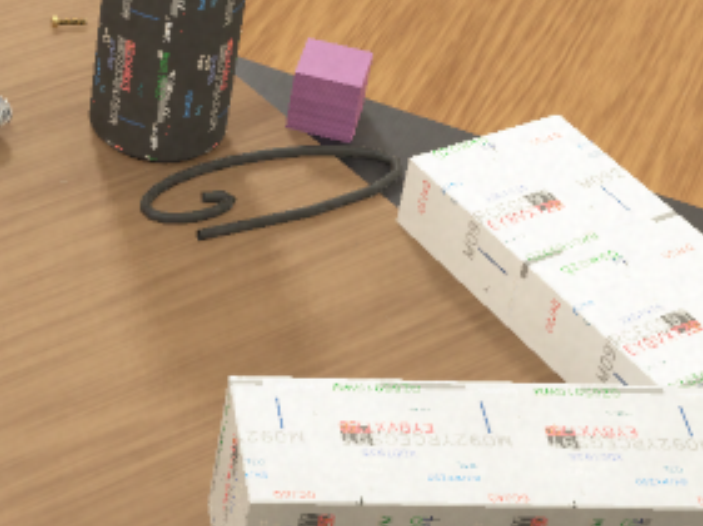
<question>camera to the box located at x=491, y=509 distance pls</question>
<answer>around 829 mm</answer>
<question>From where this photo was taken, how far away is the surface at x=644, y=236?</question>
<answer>around 1024 mm</answer>
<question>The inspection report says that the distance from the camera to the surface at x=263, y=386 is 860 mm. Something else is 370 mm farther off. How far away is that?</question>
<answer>1230 mm</answer>
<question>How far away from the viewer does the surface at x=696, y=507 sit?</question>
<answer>around 847 mm</answer>
